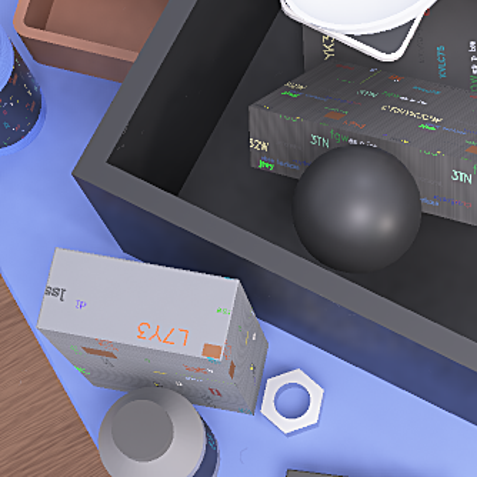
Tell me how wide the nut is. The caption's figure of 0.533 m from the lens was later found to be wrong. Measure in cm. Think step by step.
Depth: about 115.7 cm
Opposite edges: (267, 381), (318, 424)
Size in pixels = sqrt((318 - 267)^2 + (424 - 381)^2) = 67 px
Focal length: about 2070 px
Real size = depth * size in pixels / focal length = 115.7 * 67 / 2070 = 3.7 cm
